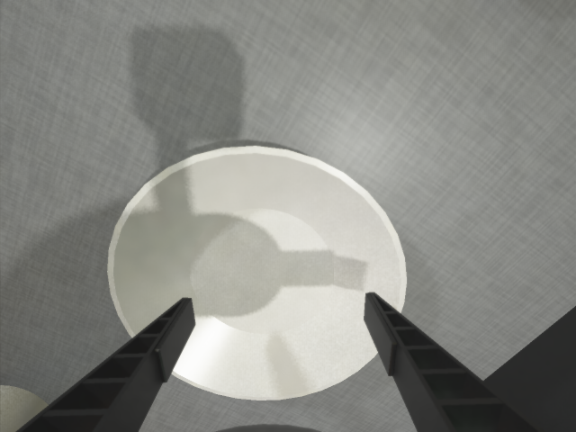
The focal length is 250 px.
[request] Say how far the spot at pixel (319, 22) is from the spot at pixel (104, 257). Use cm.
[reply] 17.6 centimeters
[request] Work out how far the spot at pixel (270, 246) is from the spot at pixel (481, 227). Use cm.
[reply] 12.4 centimeters
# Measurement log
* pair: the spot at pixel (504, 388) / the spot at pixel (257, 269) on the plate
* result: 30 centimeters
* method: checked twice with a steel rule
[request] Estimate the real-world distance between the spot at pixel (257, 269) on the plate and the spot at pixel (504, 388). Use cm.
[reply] 30 centimeters
